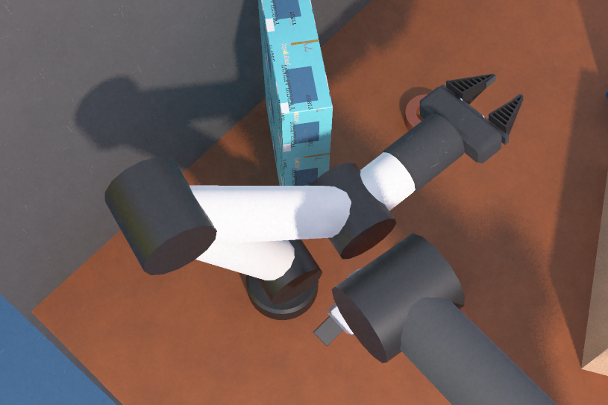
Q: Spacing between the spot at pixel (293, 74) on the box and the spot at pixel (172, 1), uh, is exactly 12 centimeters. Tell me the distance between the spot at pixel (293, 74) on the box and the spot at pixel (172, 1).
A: 12 centimeters.
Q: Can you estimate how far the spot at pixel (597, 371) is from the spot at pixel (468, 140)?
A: 29.3 centimeters.
